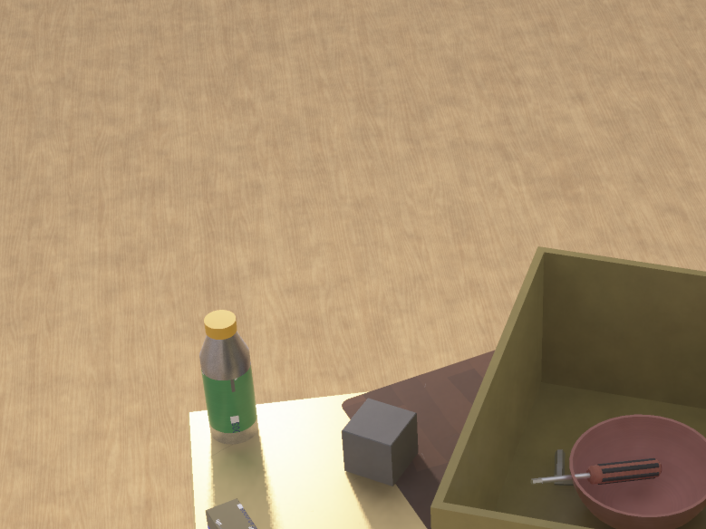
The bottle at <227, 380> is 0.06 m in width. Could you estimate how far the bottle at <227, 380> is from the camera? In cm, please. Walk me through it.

Physical size ~ 6.0 cm (given)
Edges: (203, 380), (251, 373)
Apparent size = sqrt((251 - 203)**2 + (380 - 373)**2) = 49 px
Focal length ~ 1660 px
Depth = focal length * physical size / apparent size = 1660 * 6.0 / 49 = 203.3 cm
